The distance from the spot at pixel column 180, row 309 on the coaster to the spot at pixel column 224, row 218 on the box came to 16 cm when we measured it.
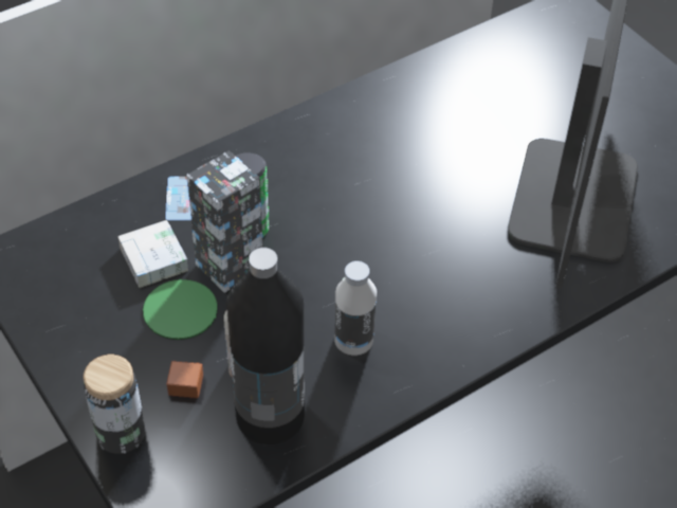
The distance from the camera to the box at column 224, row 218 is 157 cm.
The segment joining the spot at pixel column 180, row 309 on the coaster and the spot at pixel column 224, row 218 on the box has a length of 16 cm.
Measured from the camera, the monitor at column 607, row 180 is 181 cm away.
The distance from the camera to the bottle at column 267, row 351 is 137 cm.
